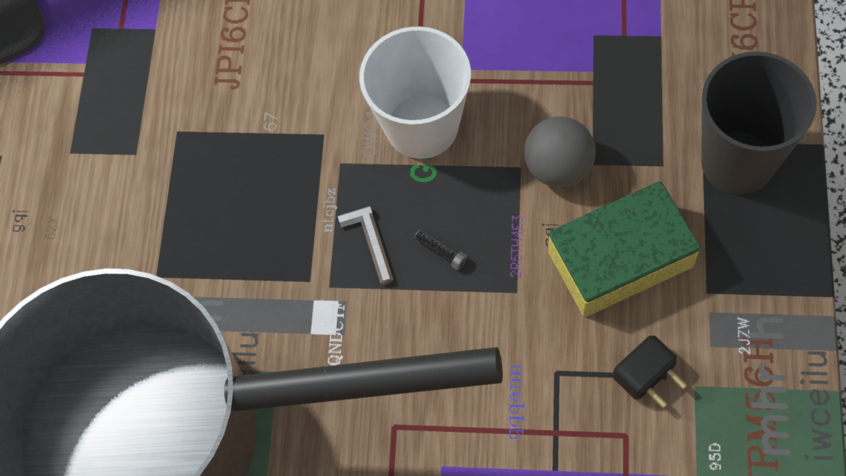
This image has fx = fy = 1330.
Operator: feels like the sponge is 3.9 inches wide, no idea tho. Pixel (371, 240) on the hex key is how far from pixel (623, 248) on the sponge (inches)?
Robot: 7.1 inches
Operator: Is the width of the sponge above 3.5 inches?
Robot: no
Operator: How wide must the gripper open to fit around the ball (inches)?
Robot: 2 inches
